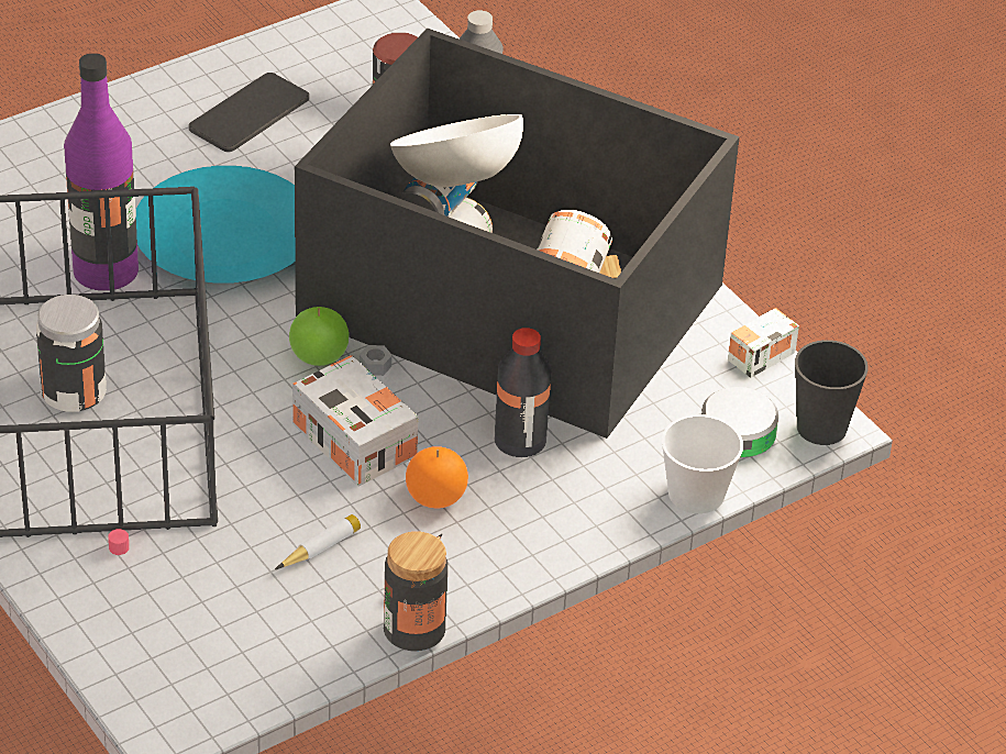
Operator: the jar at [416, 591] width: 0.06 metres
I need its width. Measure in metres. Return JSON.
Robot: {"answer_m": 0.06}
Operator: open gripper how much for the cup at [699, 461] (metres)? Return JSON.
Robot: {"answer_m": 0.07}
